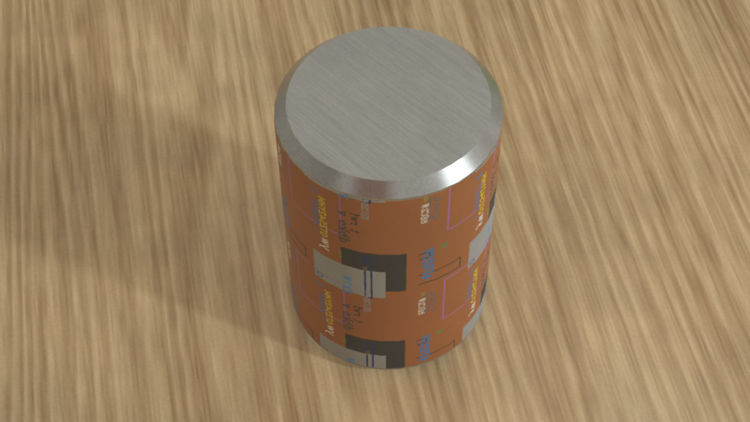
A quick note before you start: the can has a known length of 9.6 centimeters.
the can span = 9.6 centimeters
